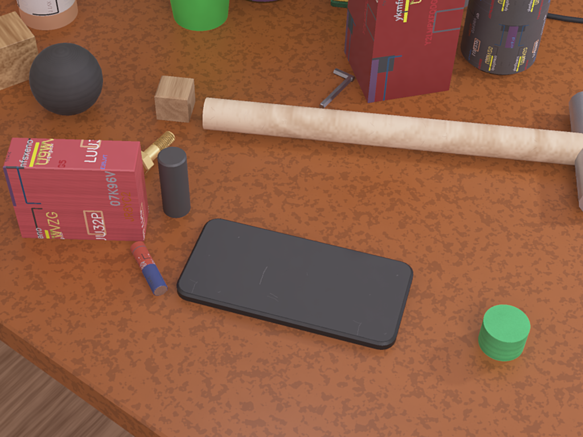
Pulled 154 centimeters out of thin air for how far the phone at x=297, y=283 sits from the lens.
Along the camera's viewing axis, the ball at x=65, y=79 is 75 centimeters out.
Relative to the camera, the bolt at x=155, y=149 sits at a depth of 75 centimeters.
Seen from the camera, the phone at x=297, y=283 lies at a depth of 67 centimeters.
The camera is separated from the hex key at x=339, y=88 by 81 centimeters.
